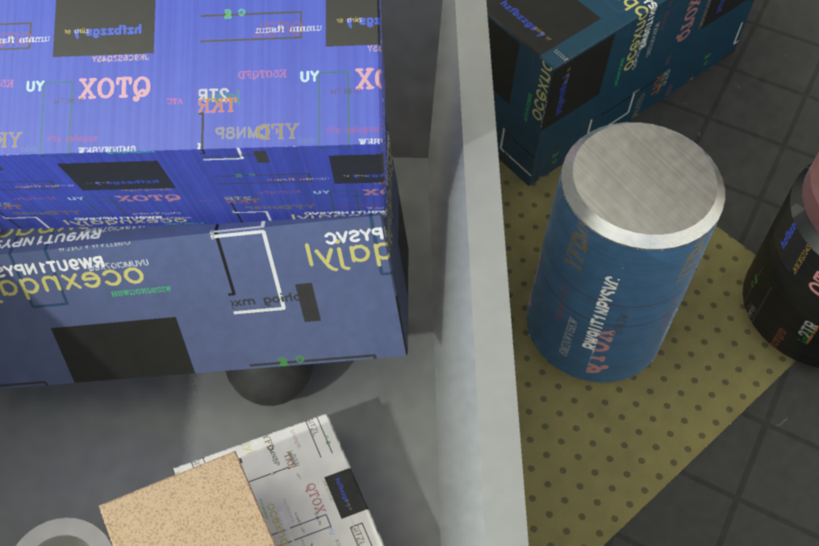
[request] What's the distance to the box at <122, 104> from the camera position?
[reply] 375 mm
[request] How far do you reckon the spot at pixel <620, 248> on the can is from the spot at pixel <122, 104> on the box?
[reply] 210 mm
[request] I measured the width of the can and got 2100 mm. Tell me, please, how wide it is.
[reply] About 64 mm, going by the photo. Is 2100 mm a typo?
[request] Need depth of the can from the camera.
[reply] 456 mm
